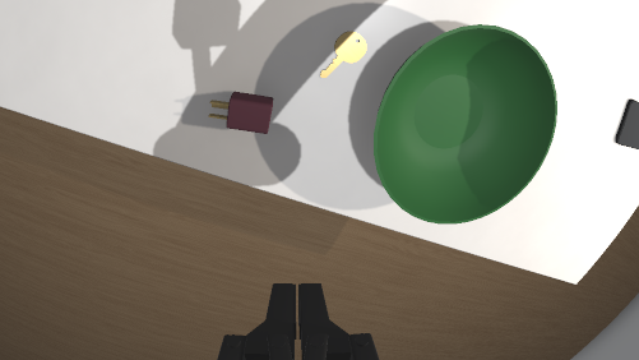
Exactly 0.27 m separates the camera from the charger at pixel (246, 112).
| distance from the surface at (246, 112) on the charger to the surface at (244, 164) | 0.07 m. |
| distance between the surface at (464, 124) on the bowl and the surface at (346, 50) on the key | 0.14 m. |
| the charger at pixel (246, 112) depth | 0.27 m. |
